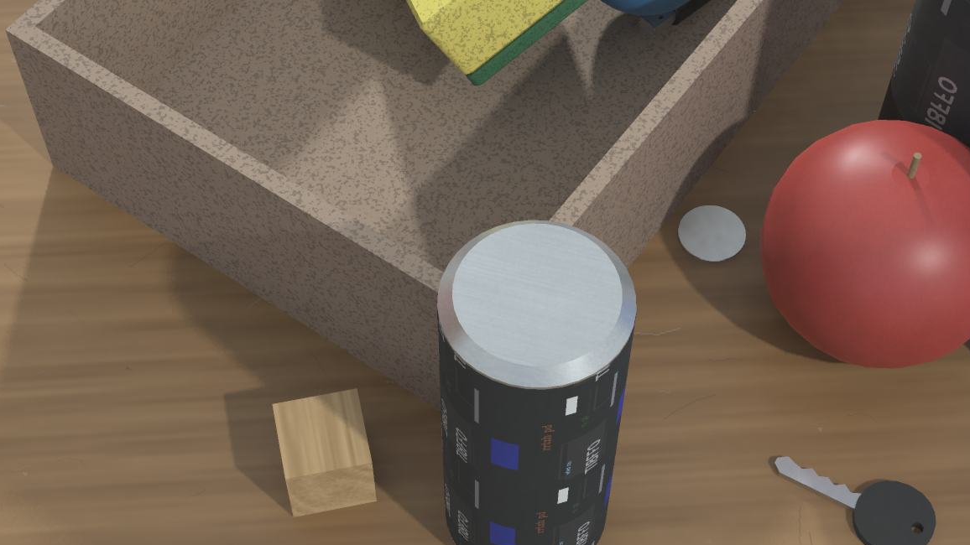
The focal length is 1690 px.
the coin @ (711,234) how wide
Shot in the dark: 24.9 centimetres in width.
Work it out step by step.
Depth ≈ 61.9 cm
Opposite edges: (677, 234), (746, 234)
Span in pixels = 746 - 677 = 69 px
Real span = depth × span in pixels / focal length = 61.9 × 69 / 1690 = 2.5 cm
